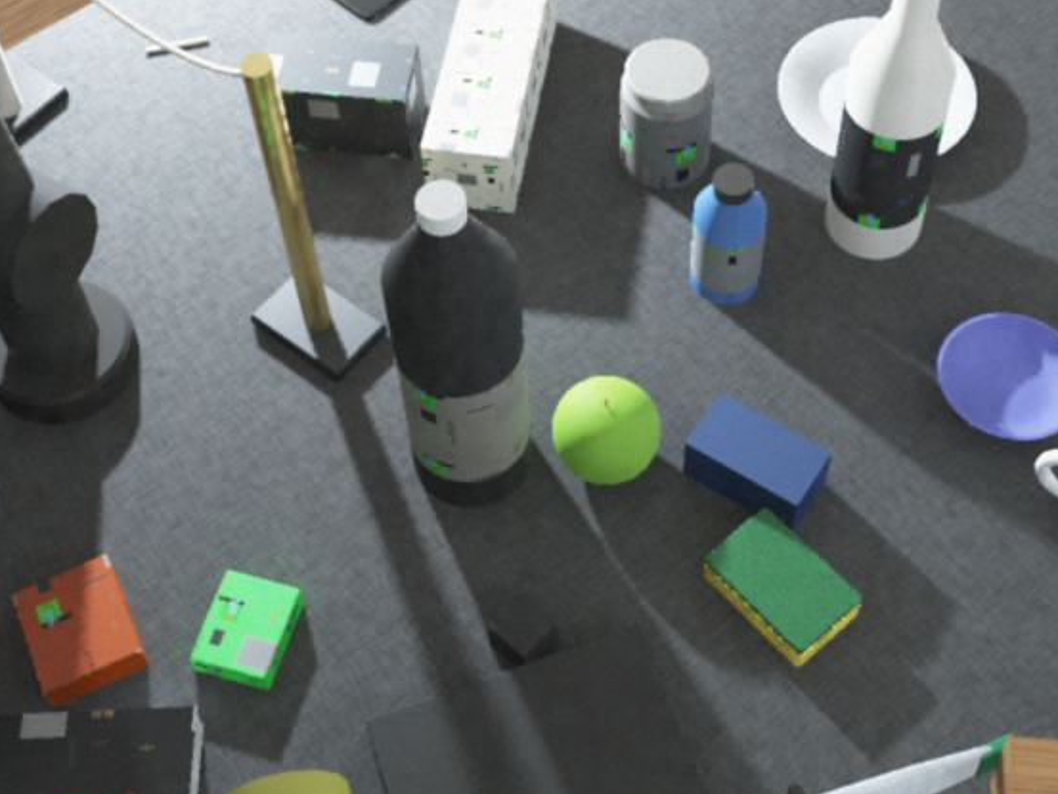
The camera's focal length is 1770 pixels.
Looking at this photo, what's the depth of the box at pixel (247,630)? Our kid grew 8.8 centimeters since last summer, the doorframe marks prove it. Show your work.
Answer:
Physical size ≈ 5.8 cm
Endpoints: (209, 614), (285, 644)
Size in the image = √((285 − 209)² + (644 − 614)²) = 82 px
Depth = focal length × physical size ÷ size in the image = 1770 × 5.8 ÷ 82 = 125.2 cm
